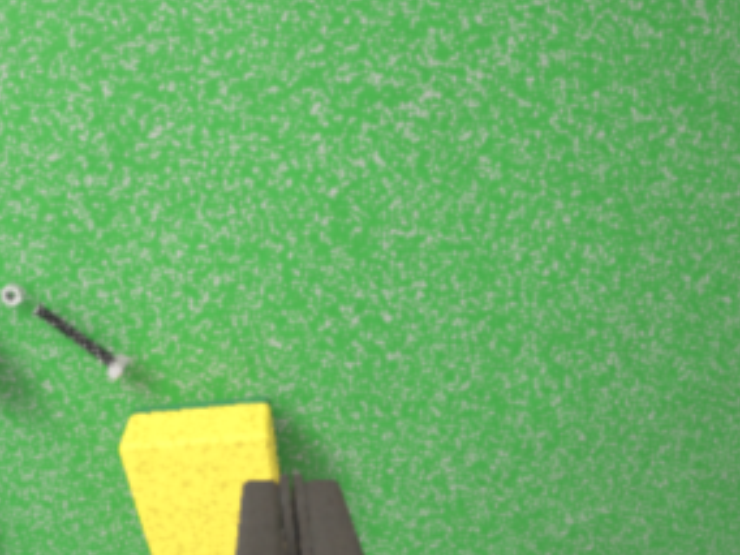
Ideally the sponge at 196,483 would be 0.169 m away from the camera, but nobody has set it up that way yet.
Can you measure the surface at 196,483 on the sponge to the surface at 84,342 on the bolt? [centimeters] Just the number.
8.8
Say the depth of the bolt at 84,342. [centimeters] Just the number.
28.3
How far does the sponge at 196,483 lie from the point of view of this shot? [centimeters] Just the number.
28.8
